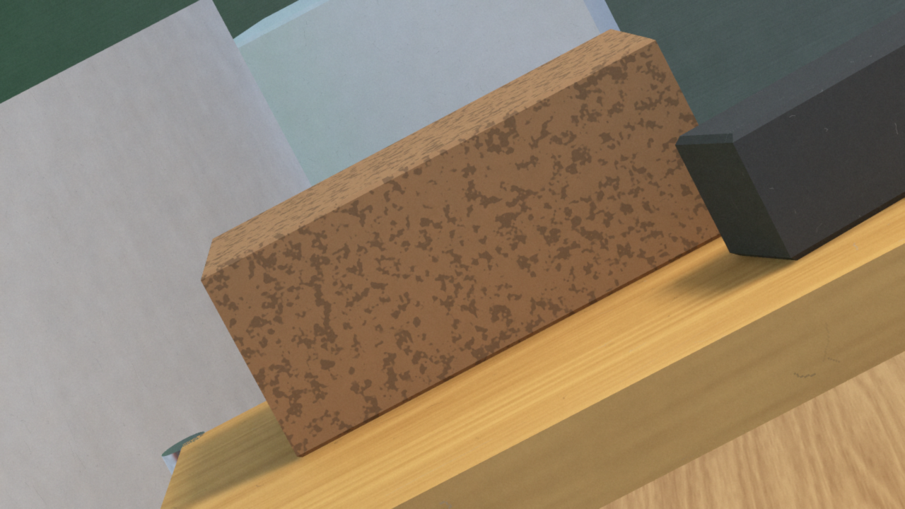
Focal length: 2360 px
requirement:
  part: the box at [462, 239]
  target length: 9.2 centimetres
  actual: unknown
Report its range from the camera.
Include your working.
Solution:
Actual span ≈ 9.7 cm
Endpoints: (242, 356), (694, 117)
Span in pixels = √((694 - 242)² + (356 - 117)²) = 511 px
Depth = focal length · actual span / span in pixels = 2360 · 9.7 / 511 = 44.8 cm
